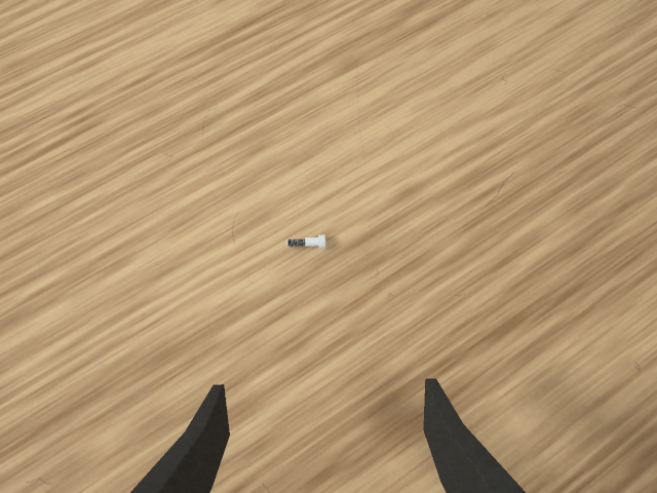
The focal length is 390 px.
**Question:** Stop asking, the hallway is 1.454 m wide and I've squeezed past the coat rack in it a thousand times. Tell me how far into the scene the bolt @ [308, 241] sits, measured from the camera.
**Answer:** 0.213 m

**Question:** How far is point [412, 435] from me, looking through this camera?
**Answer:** 0.194 m

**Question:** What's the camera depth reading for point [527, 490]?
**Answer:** 0.189 m

